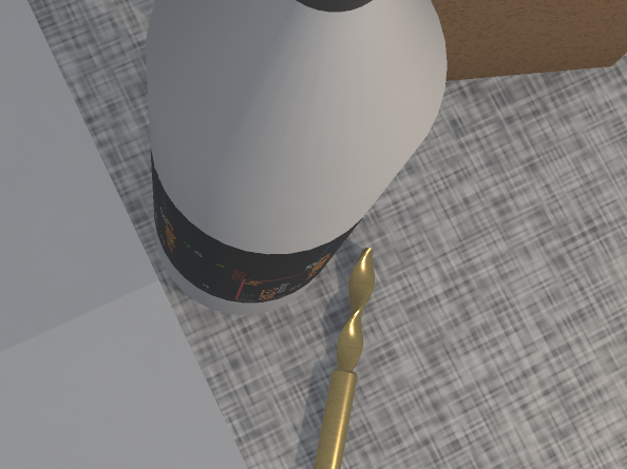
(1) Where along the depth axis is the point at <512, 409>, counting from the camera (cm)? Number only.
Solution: 52.9
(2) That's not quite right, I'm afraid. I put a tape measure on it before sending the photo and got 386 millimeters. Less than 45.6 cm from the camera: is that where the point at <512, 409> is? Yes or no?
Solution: Yes.
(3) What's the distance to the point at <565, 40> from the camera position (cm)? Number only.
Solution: 38.4
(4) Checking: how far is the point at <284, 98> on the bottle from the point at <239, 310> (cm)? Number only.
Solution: 18.3
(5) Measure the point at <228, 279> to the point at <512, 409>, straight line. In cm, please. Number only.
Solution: 13.1
